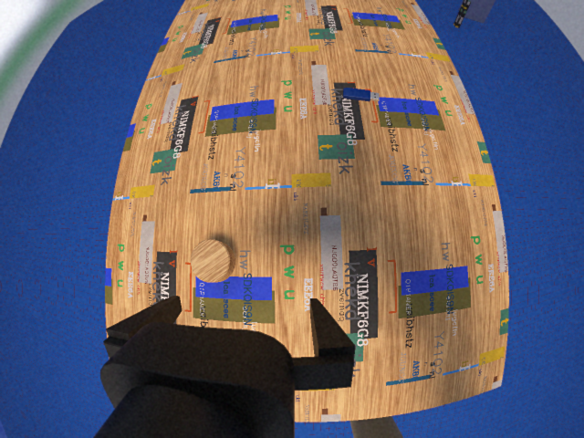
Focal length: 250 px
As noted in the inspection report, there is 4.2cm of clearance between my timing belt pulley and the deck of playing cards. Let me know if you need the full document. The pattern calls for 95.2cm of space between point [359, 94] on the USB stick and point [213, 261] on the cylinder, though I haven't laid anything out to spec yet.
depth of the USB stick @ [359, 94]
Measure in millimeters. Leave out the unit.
291

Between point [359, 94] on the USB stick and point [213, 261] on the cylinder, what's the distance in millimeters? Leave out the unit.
270

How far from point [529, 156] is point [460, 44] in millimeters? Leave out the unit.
1054

